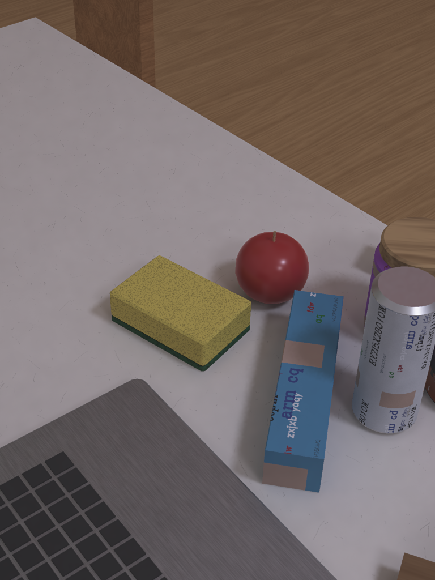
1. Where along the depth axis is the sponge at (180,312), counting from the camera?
77.1 cm
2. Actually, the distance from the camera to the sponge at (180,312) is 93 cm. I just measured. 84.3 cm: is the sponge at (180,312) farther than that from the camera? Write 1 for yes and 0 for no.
1
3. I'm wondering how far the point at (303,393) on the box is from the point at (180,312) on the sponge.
16.7 cm
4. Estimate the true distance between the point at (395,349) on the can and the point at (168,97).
70.2 cm
